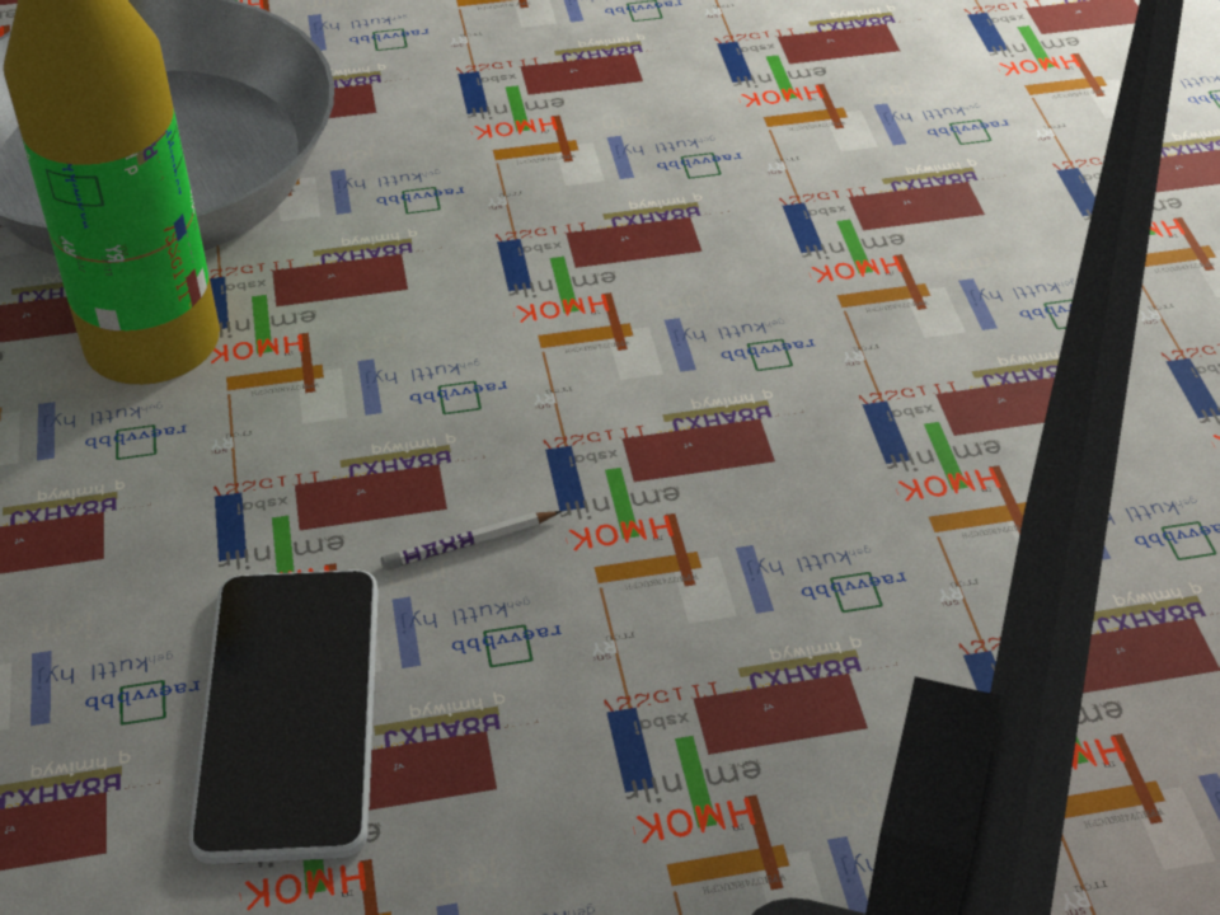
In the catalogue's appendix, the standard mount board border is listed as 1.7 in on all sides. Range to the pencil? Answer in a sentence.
I'd estimate 37.3 in.
